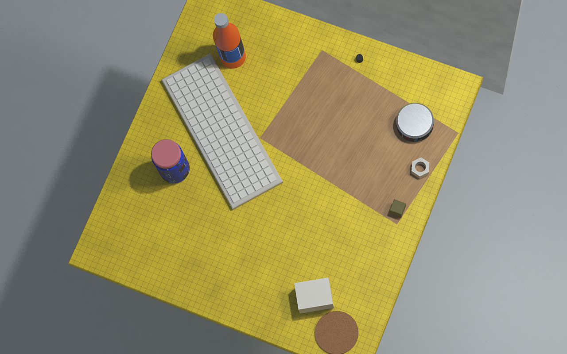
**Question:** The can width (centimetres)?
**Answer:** 8 cm

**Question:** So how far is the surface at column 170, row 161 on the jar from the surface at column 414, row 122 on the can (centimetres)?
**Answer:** 56 cm

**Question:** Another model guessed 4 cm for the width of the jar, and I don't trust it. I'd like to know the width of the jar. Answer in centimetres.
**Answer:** 7 cm

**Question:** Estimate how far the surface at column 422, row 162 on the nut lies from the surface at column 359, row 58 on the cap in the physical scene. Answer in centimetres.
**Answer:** 29 cm

